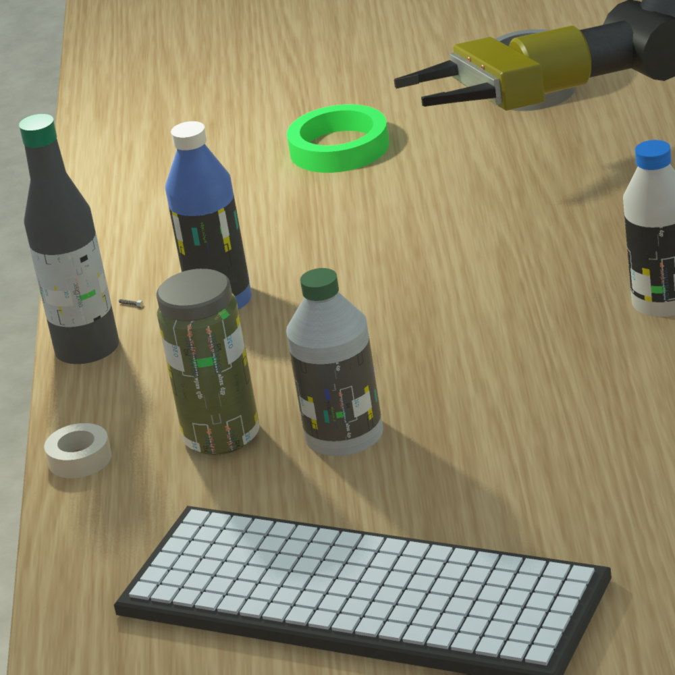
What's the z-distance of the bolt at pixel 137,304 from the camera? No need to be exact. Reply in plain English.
The depth is 2.3 m.
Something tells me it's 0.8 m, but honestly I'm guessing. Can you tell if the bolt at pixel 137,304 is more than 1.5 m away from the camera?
yes
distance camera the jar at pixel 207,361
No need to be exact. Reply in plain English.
Around 2 m.
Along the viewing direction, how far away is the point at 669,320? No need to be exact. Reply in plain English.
Close to 2.1 m.
